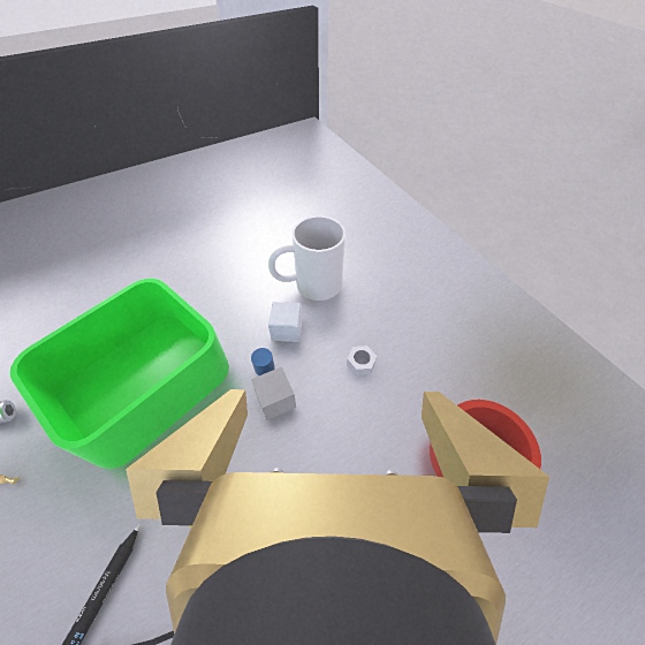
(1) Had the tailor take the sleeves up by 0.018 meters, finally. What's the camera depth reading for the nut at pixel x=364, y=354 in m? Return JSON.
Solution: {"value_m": 0.446}
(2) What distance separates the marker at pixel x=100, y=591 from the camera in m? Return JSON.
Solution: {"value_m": 0.303}
